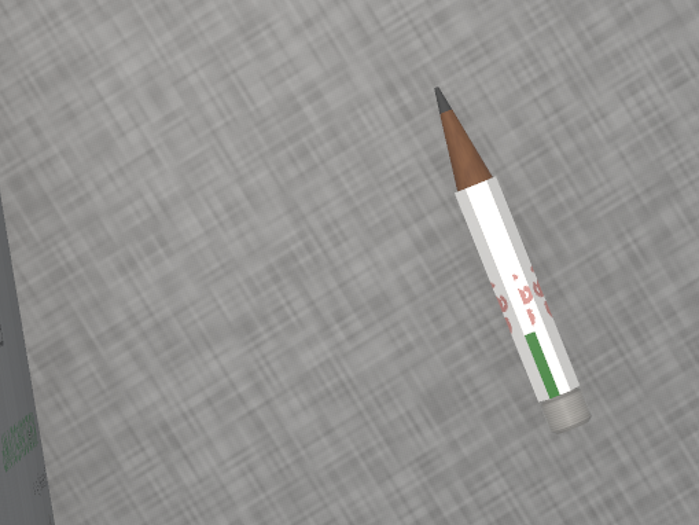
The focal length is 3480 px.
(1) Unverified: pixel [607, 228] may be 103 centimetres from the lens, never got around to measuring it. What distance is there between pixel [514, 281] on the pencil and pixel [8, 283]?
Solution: roughly 12 centimetres
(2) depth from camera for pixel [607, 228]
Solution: roughly 82 centimetres
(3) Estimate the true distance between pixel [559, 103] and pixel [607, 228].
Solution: roughly 3 centimetres
